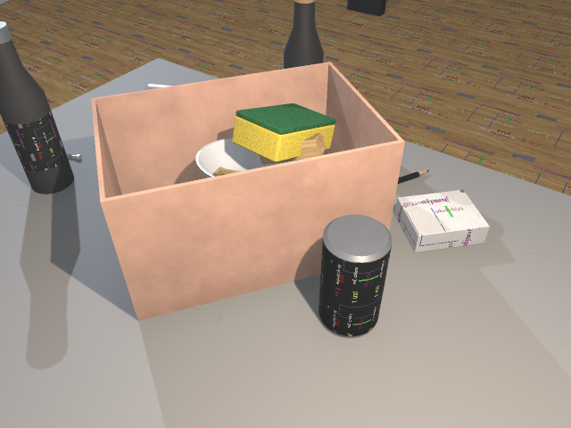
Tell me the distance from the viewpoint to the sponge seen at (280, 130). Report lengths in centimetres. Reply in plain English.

The camera is separated from the sponge seen at (280, 130) by 53.9 cm.

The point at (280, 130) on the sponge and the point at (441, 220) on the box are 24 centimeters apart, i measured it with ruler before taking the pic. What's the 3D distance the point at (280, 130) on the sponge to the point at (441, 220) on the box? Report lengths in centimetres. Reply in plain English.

Straight-line distance, the point at (280, 130) on the sponge to the point at (441, 220) on the box: 24 cm.

